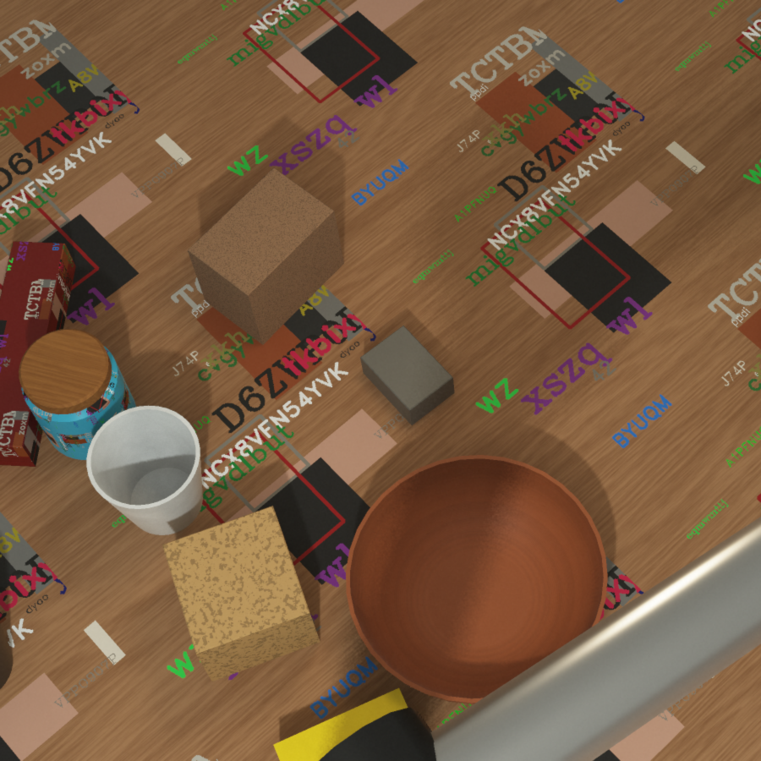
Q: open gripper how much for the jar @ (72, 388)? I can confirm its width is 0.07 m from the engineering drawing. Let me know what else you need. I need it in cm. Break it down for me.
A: Actual size = 7.0 cm (from the question)
No estimate is needed, so the answer is 7.0 cm.
